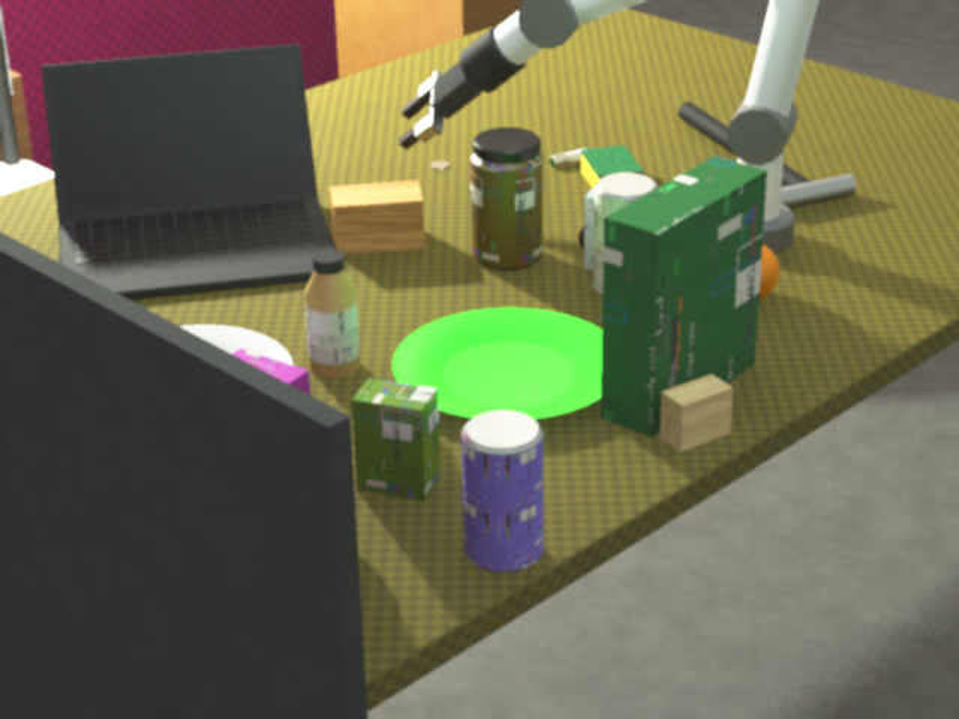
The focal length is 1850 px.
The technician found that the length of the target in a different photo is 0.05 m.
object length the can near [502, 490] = 0.13 m
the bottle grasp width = 0.05 m
